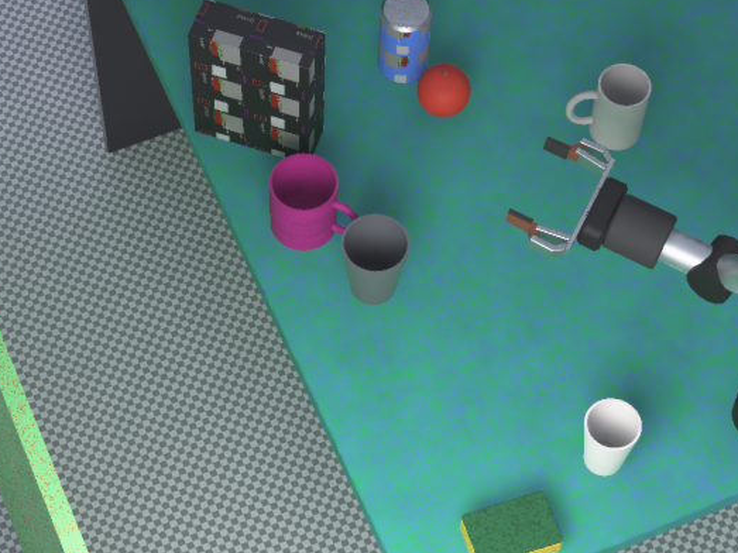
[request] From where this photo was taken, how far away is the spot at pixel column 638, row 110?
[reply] About 2.74 meters
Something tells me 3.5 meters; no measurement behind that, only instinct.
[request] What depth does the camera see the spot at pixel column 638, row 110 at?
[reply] About 2.74 meters
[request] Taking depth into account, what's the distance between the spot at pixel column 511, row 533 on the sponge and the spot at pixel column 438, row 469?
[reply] About 0.13 meters
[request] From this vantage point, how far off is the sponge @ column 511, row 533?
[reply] About 2.51 meters
